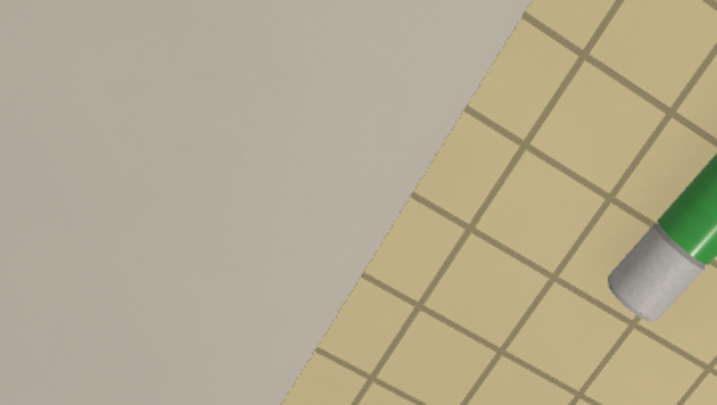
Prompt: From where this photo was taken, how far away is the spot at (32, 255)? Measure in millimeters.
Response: 187

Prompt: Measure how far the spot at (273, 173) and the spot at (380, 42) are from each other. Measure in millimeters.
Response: 31

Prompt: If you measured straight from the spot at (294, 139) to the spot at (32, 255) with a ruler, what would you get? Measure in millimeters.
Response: 55

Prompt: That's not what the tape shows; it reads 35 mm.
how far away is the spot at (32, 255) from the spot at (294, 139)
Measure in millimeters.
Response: 35

